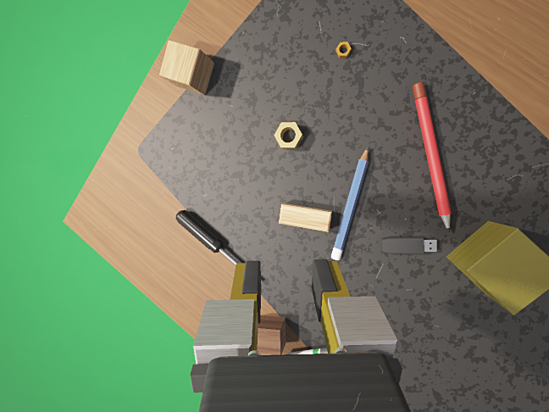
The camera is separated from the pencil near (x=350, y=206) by 12 in.
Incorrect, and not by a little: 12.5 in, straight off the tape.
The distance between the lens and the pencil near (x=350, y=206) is 12.5 in.
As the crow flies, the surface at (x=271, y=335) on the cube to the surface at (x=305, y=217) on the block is 5.3 in.
